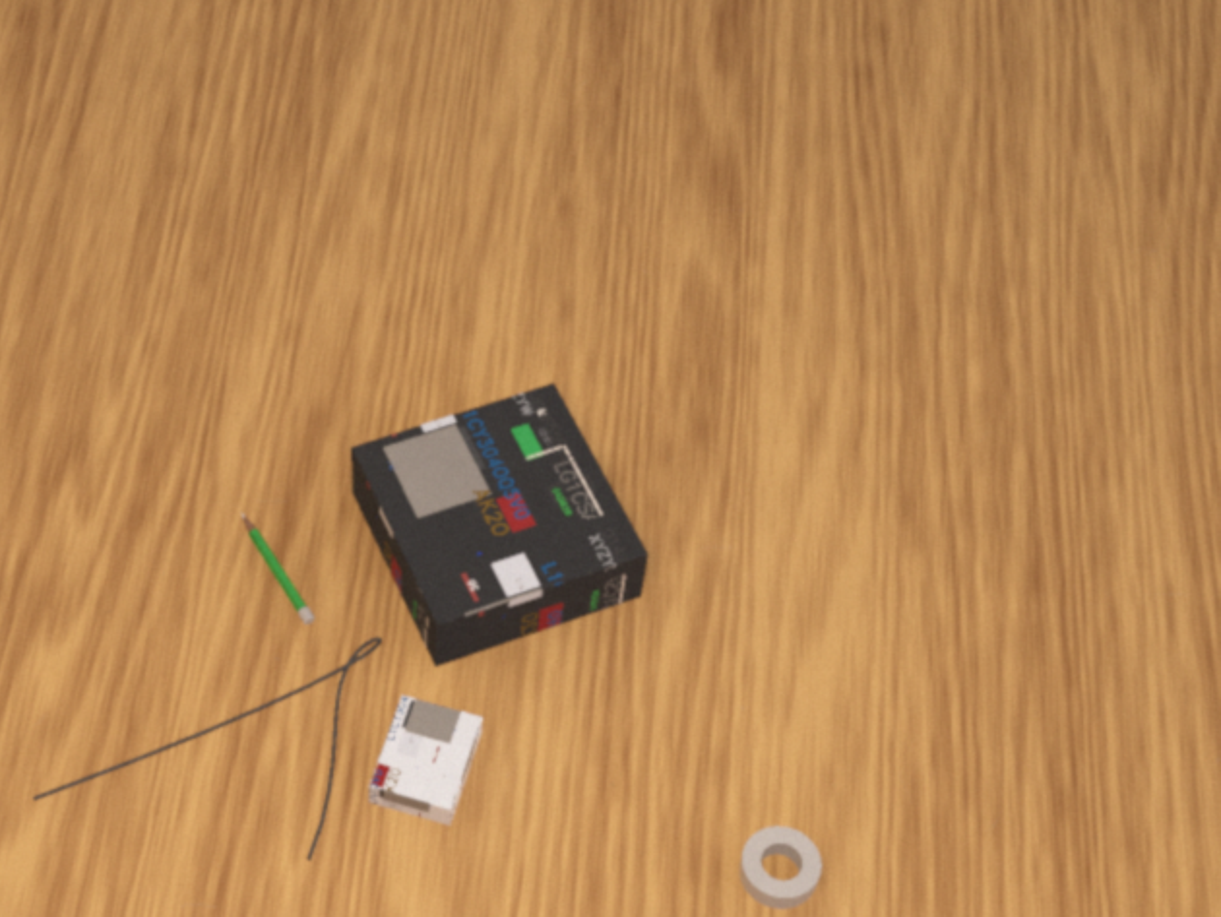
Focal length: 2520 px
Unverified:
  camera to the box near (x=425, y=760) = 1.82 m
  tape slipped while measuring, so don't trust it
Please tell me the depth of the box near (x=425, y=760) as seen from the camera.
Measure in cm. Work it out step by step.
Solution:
True span: about 6.7 cm
Opposite edges: (384, 746), (465, 773)
Span in pixels = sqrt((465 - 384)^2 + (773 - 746)^2) = 85 px
Distance = focal length * true span / span in pixels = 2520 * 6.7 / 85 = 198.6 cm
